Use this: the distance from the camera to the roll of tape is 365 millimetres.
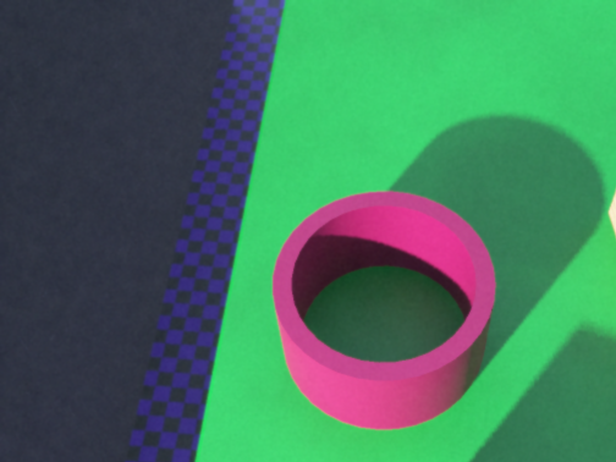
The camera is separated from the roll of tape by 365 millimetres.
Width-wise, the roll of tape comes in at 74 millimetres.
